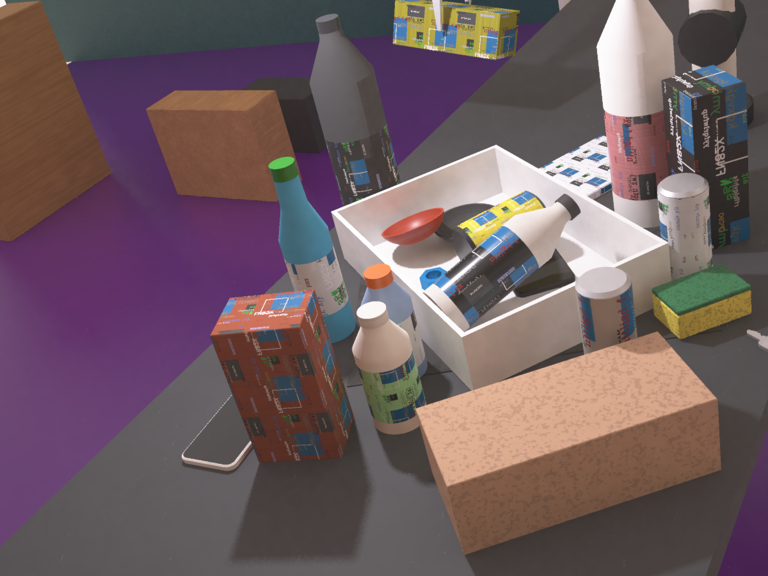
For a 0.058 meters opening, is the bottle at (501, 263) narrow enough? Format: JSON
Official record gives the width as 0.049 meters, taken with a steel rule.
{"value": true}
